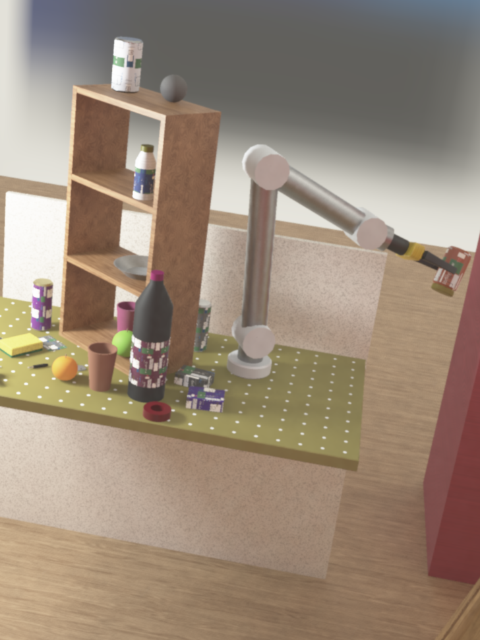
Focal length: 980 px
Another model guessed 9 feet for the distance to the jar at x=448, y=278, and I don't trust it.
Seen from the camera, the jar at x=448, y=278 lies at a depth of 8 feet.
